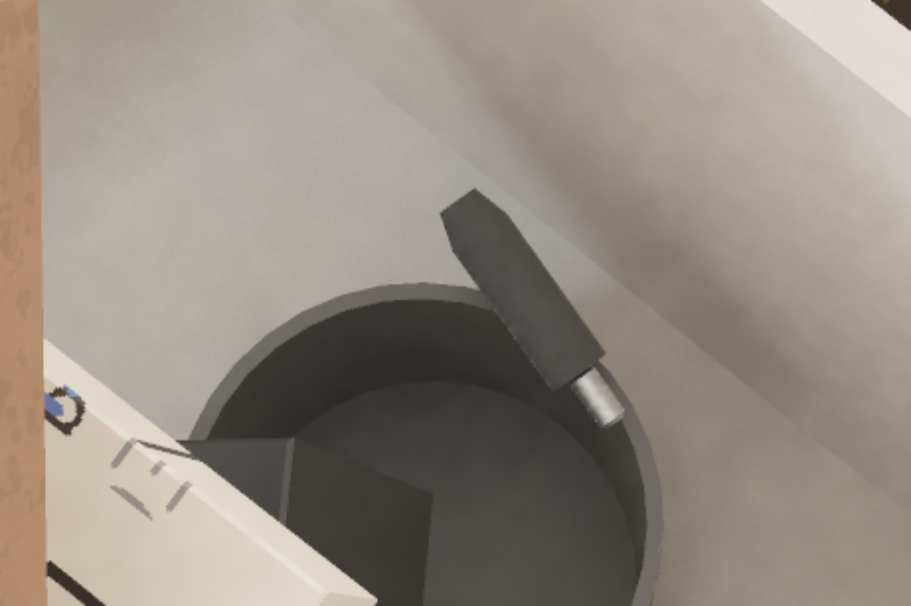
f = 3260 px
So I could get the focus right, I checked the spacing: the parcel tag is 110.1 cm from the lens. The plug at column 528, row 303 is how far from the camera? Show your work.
True size ≈ 4.8 cm
Edge pixels: (456, 200), (615, 422)
Size in the image = √((615 - 456)² + (422 - 200)²) = 273 px
Depth = focal length × true size / size in the image = 3260 × 4.8 / 273 = 57.3 cm
